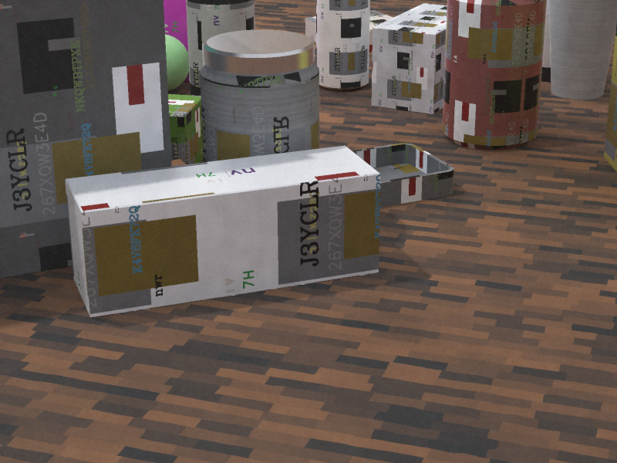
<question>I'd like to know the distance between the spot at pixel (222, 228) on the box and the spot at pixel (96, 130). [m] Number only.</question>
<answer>0.112</answer>
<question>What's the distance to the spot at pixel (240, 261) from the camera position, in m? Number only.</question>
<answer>0.745</answer>
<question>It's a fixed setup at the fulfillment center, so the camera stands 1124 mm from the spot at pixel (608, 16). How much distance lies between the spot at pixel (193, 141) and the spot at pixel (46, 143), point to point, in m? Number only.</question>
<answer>0.22</answer>
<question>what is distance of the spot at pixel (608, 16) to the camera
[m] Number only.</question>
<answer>1.124</answer>
